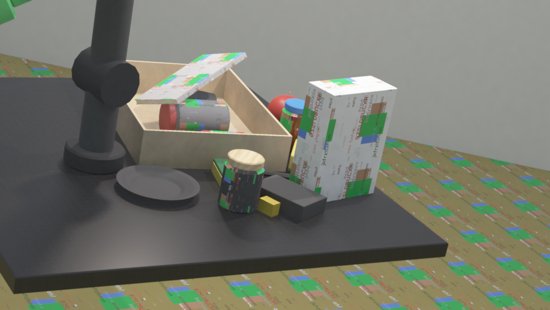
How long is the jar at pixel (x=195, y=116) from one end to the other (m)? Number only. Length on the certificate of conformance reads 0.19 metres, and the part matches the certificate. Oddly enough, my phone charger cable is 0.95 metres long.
0.19

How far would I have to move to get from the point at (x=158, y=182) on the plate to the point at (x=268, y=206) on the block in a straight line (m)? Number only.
0.28

